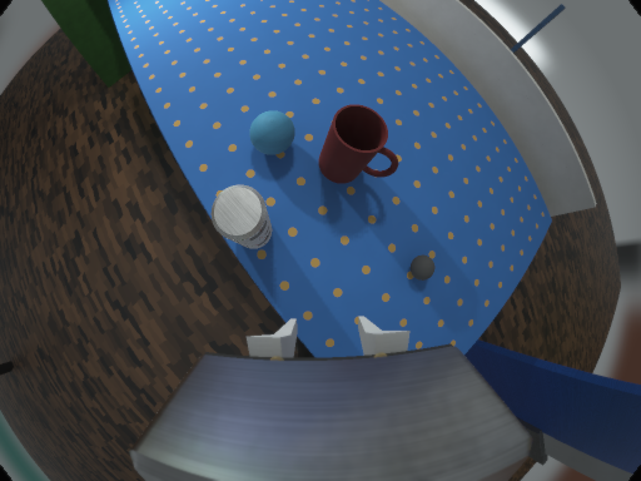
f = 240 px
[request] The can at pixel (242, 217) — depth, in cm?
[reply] 21.1
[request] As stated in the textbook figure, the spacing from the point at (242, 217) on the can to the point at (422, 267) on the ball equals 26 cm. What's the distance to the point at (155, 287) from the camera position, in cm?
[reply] 102
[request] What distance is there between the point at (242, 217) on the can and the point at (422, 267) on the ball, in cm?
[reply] 26
